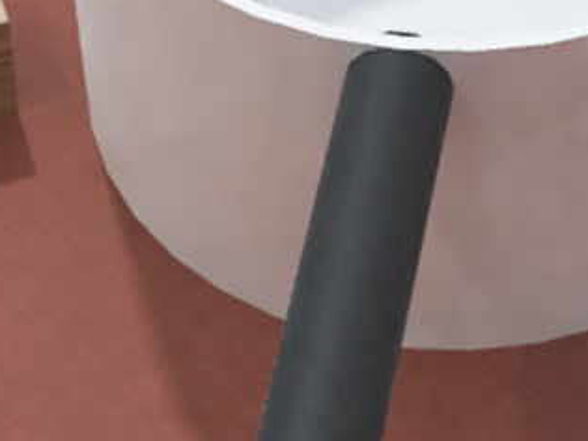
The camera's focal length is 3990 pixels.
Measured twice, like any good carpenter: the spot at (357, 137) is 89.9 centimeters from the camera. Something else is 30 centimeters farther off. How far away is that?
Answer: 119.9 centimeters.
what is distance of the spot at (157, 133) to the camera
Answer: 99.8 centimeters.
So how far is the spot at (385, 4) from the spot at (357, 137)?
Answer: 19 centimeters.
